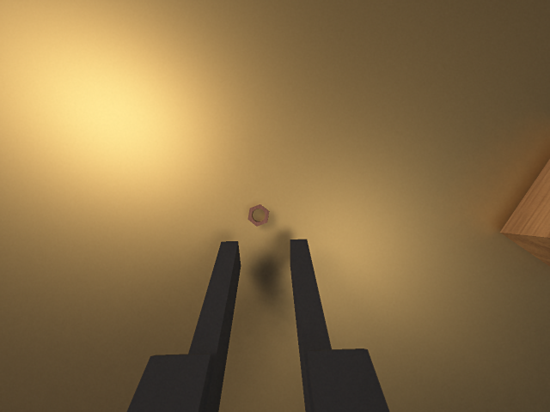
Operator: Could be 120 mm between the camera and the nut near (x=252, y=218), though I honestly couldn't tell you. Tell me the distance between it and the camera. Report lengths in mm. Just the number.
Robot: 163
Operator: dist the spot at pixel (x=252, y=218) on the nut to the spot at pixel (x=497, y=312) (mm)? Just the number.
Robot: 177
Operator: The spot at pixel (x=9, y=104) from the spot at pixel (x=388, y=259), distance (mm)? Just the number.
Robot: 280
